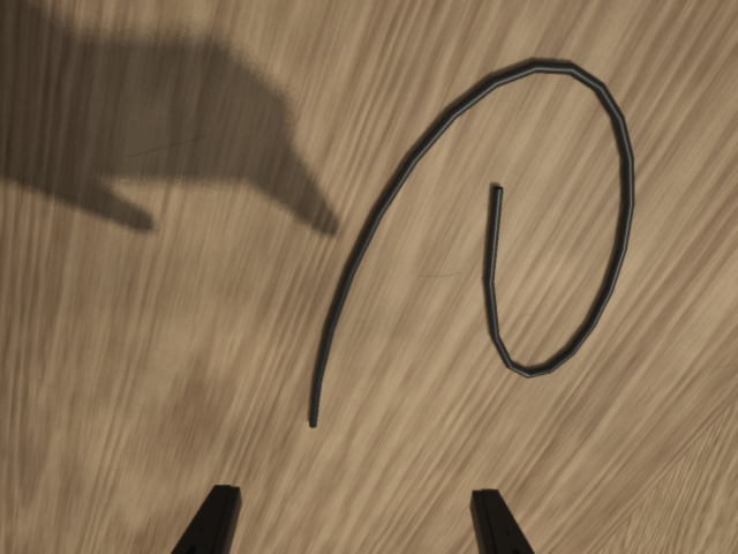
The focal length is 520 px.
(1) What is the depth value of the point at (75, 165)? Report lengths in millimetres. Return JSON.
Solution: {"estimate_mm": 191}
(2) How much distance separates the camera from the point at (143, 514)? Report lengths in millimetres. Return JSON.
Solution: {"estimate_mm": 274}
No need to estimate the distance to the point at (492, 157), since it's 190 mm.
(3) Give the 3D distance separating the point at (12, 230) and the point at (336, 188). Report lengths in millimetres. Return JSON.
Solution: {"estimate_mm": 127}
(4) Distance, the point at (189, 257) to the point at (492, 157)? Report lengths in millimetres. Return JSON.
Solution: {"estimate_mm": 123}
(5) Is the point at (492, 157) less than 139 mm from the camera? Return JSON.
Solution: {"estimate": false}
